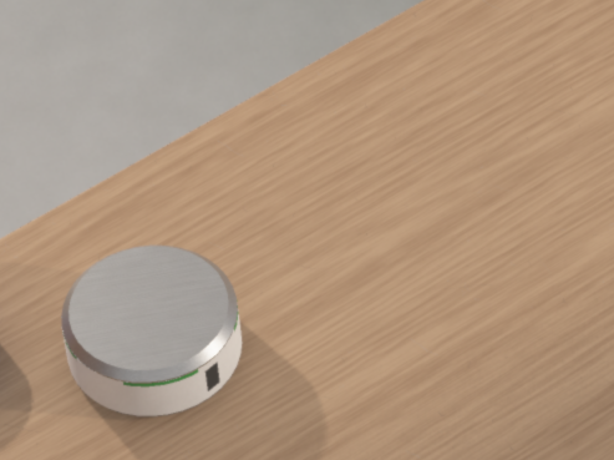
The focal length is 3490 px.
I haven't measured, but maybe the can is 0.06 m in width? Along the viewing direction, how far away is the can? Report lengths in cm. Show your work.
Physical size ≈ 8.3 cm
Edges: (65, 341), (238, 320)
Size in the image = √((238 - 65)² + (341 - 320)²) = 174 px
Distance from the camera = focal length × physical size / size in the image = 3490 × 8.3 / 174 = 166.5 cm
